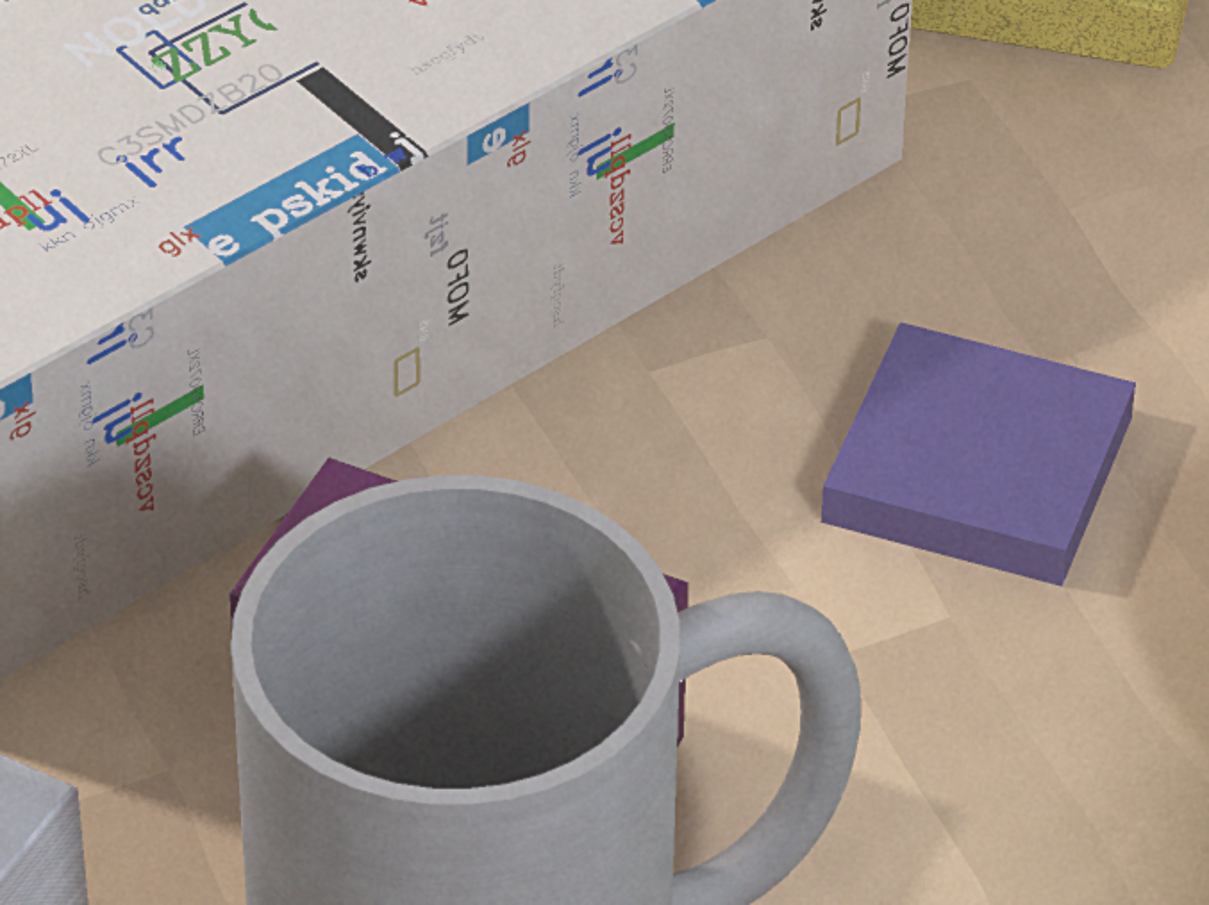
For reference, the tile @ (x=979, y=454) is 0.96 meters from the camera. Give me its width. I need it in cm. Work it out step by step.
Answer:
Distance from the camera ≈ 96.0 cm (as stated)
Opposite edges: (854, 419), (1102, 485)
Size in pixels = sqrt((1102 - 854)^2 + (485 - 419)^2) = 257 px
Focal length ≈ 5200 px
Actual size = distance from the camera * size in pixels / focal length = 96.0 * 257 / 5200 = 4.7 cm
